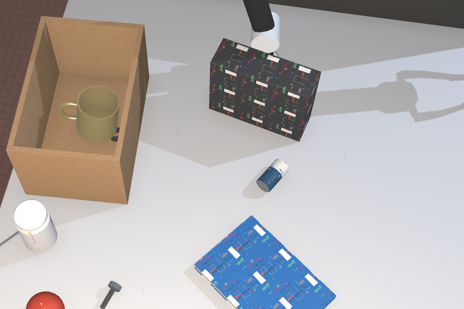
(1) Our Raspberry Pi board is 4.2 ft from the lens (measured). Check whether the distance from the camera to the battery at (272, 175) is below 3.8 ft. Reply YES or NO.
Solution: NO
